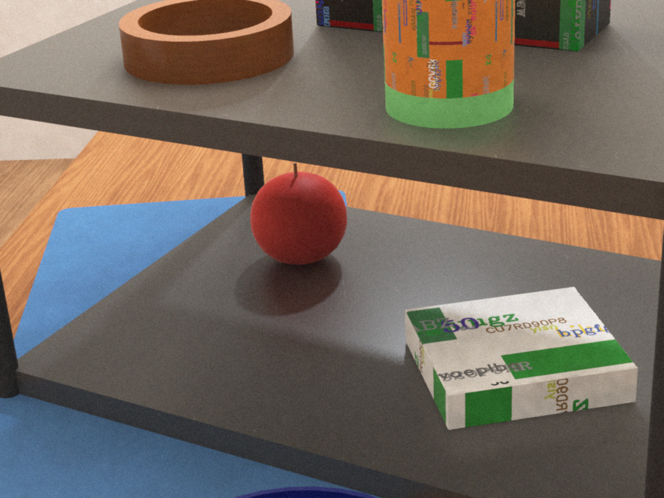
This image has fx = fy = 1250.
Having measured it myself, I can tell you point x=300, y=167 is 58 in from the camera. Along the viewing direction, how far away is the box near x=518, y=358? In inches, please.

37.4 in

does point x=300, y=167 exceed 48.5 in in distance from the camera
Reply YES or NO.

YES

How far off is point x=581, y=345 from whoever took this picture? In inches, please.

37.9 in

